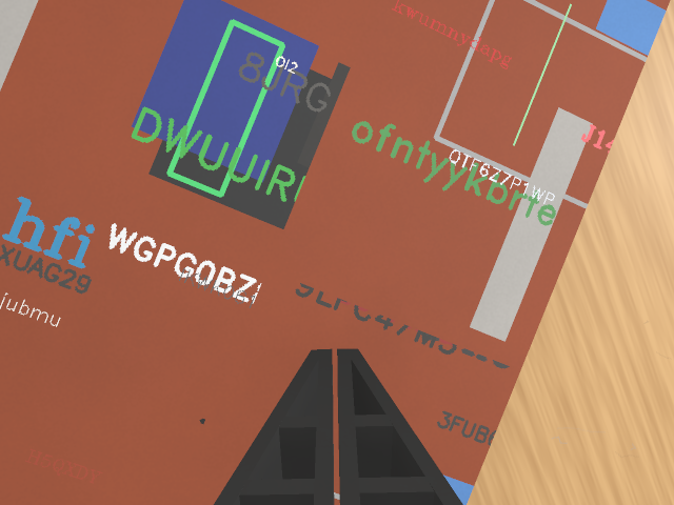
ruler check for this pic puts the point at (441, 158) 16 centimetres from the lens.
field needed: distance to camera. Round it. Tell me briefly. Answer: 16 centimetres from the camera.
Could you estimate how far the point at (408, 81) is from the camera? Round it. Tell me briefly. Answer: Depth: 16 centimetres.
